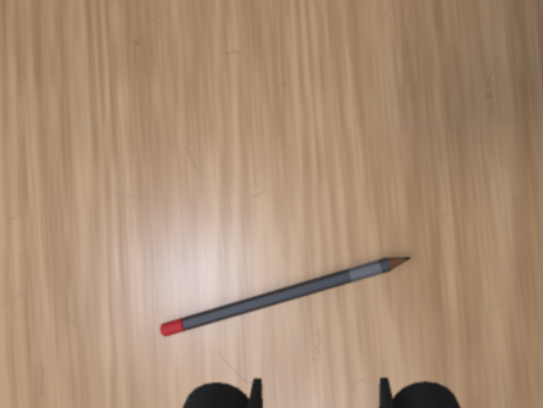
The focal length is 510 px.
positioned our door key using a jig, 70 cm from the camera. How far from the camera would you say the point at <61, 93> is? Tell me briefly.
That's 29.6 cm.
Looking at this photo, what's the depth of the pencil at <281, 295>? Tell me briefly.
The camera is 25.3 cm from the pencil at <281, 295>.
